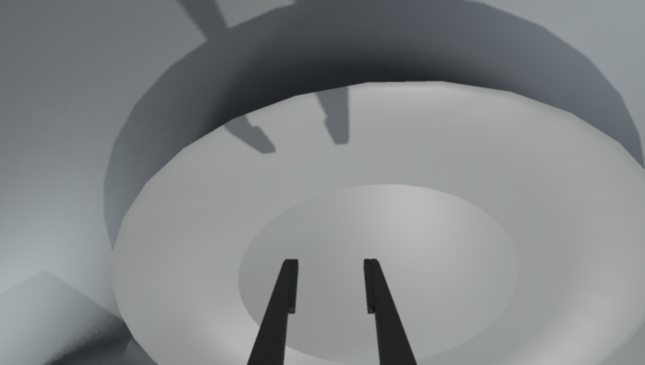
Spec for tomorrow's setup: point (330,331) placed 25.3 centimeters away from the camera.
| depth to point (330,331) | 22.9 centimeters |
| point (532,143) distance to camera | 13.5 centimeters |
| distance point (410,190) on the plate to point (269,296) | 9.8 centimeters |
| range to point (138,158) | 16.3 centimeters |
